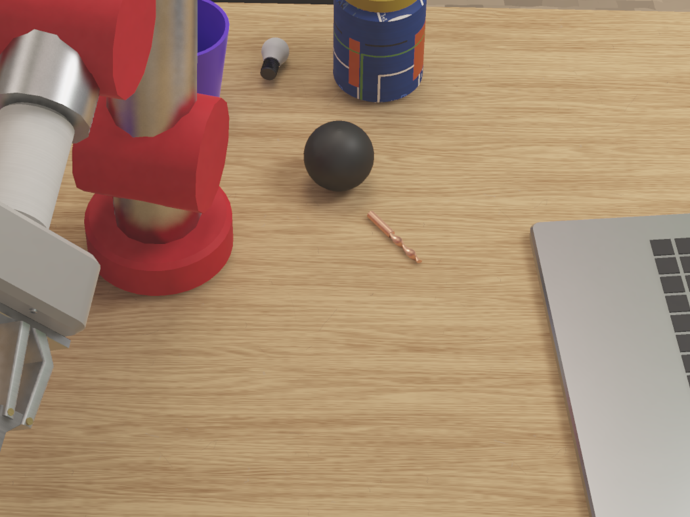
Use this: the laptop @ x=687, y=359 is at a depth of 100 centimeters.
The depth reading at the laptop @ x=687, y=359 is 100 centimeters.
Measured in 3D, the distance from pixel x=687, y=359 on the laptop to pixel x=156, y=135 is 29.7 centimeters.
